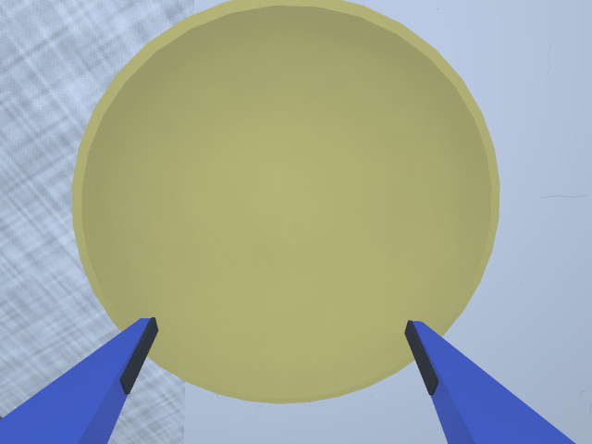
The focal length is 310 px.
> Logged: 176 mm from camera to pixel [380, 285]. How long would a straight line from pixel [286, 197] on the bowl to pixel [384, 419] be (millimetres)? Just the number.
185
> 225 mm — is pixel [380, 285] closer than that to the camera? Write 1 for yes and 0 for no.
1
